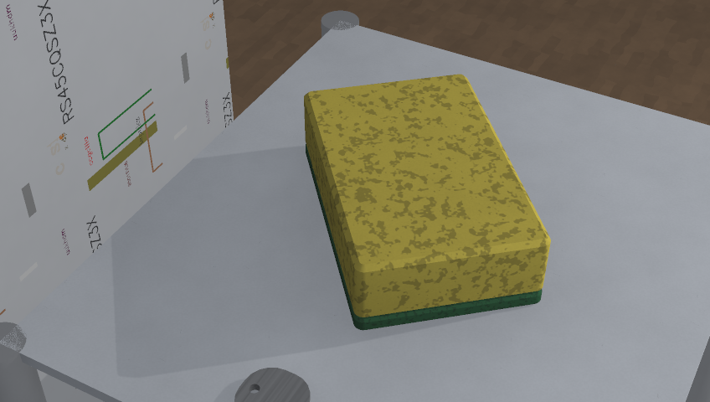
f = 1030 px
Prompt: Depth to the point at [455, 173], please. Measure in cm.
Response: 40.1 centimeters

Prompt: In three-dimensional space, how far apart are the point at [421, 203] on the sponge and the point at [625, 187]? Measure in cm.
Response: 11 centimeters

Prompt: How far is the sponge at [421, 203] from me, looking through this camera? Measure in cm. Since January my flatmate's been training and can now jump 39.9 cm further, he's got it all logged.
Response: 38.8 centimeters

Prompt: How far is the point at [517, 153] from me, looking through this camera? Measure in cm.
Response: 46.5 centimeters

